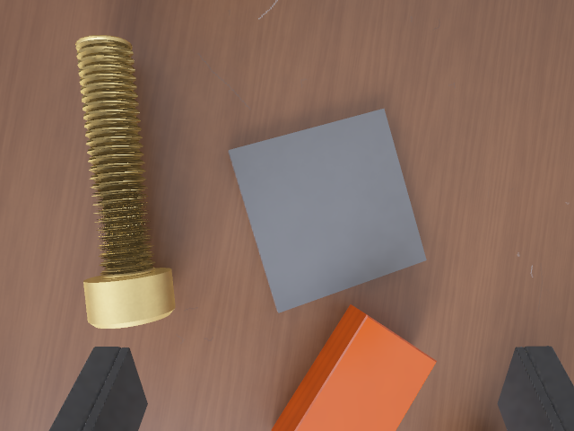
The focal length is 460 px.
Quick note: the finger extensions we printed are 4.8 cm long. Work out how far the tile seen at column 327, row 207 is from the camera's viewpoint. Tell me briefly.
The tile seen at column 327, row 207 has a depth from the camera of 16.1 cm.
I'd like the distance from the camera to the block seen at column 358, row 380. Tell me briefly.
The block seen at column 358, row 380 has a depth from the camera of 14.7 cm.
